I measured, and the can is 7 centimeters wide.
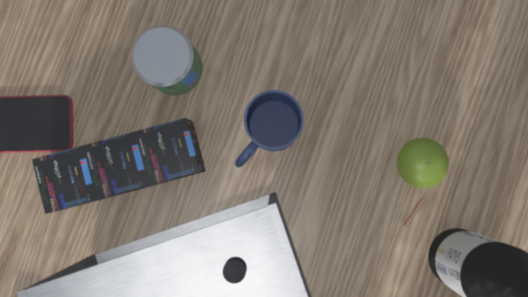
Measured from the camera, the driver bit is 86.6 centimeters away.
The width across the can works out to 7 centimeters.
